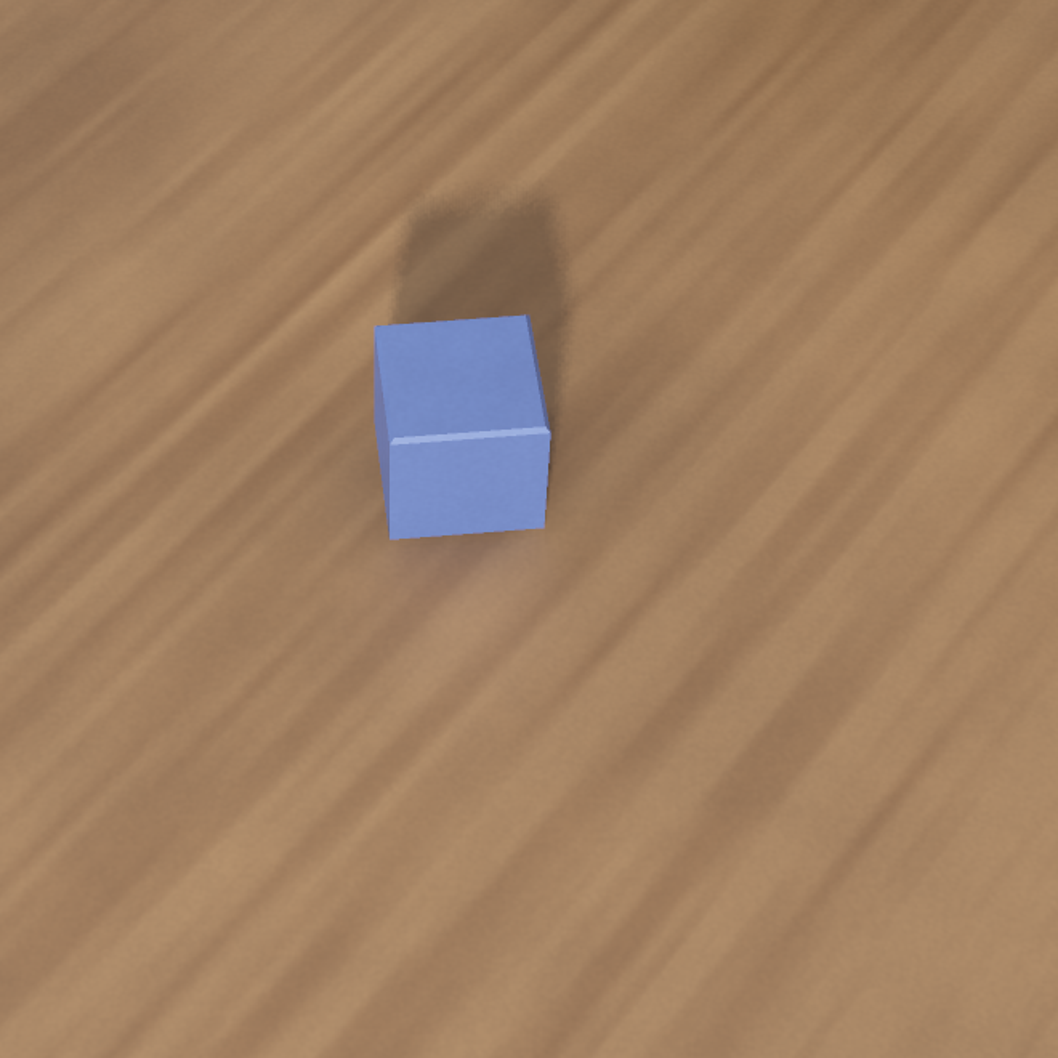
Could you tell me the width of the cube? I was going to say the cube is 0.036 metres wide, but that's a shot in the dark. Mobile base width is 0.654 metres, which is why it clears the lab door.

~0.02 metres

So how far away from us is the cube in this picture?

~0.334 metres

